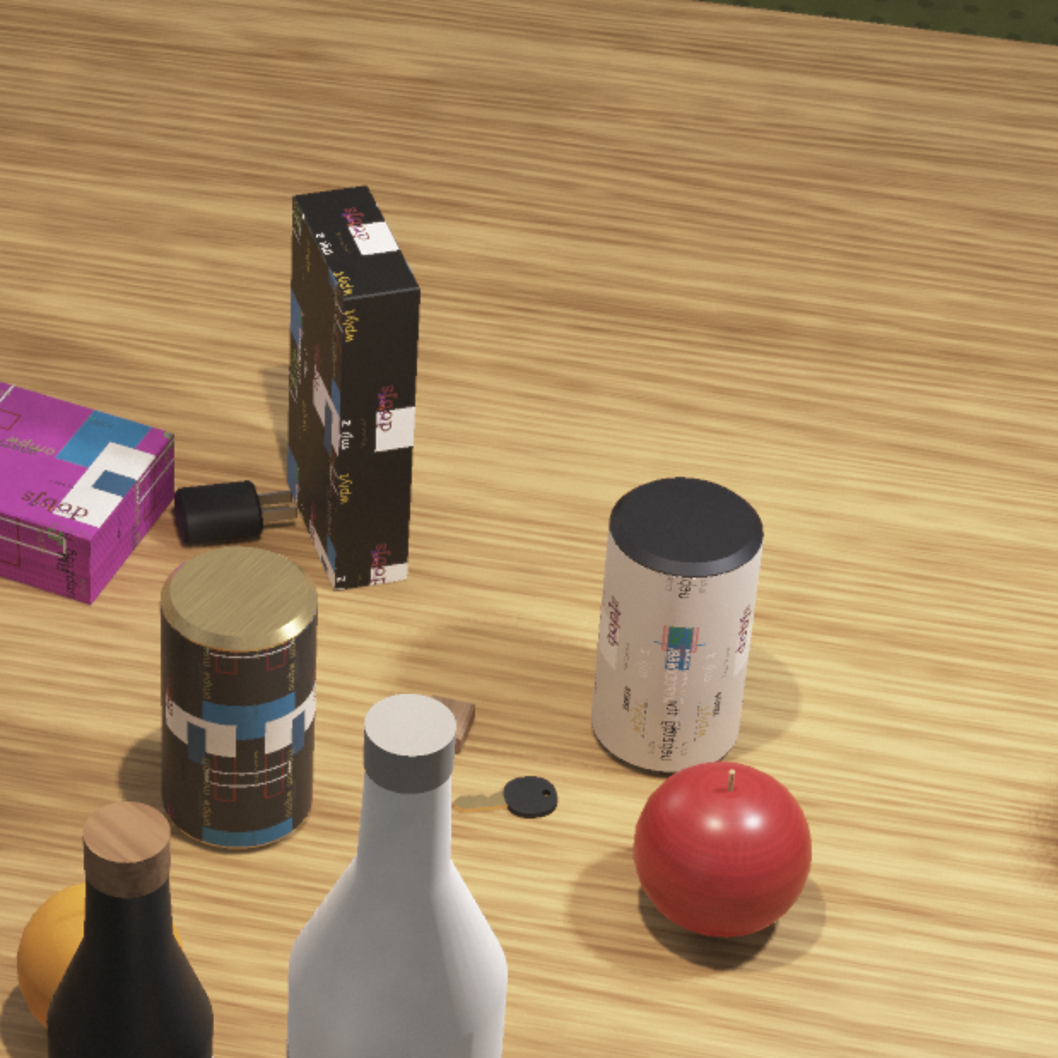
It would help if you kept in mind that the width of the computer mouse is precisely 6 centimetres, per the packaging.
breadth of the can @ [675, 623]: 6 centimetres.
